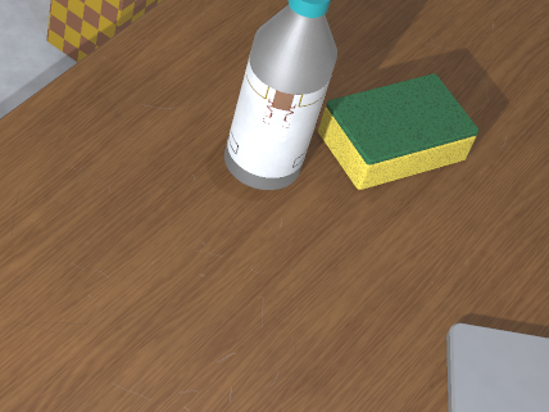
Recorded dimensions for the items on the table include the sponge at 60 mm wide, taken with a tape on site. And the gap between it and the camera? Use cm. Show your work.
True size ≈ 6.0 cm (given)
Endpoints: (385, 87), (410, 174)
Size in the image = √((410 − 385)² + (174 − 87)²) = 91 px
Focal length ≈ 1400 px
Distance from the camera = focal length × true size ÷ size in the image = 1400 × 6.0 ÷ 91 = 92.3 cm
